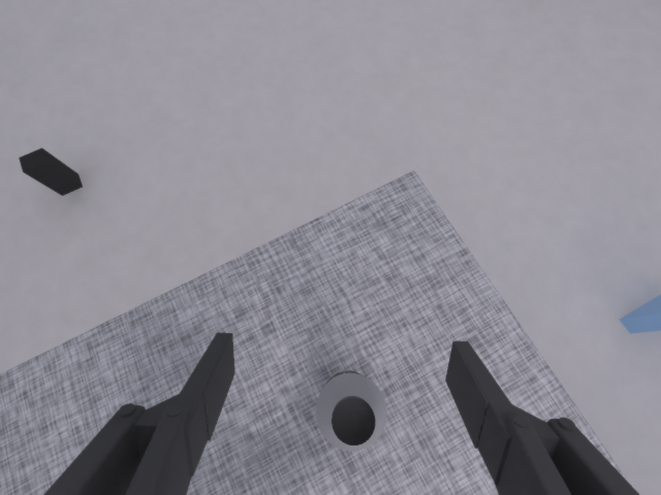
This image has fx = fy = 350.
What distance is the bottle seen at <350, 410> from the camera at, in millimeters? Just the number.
243
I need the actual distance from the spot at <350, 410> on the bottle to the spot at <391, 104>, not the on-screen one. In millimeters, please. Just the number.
1580
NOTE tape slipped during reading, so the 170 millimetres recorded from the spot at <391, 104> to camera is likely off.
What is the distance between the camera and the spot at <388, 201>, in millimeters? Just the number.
475
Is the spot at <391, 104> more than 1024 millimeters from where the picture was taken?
Yes
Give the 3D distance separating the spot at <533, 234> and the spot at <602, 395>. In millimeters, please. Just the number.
603
